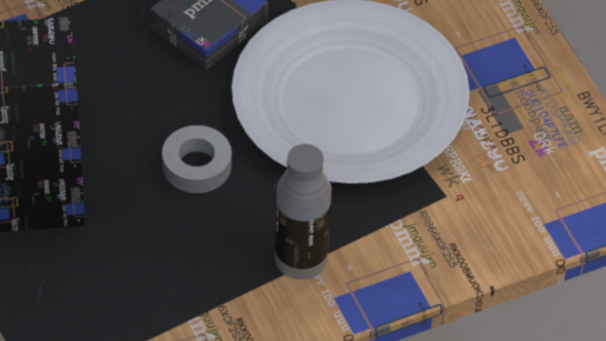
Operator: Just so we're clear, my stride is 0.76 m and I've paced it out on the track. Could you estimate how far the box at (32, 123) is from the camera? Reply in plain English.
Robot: Depth: 2.41 m.
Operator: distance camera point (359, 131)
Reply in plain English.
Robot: Close to 2.6 m.
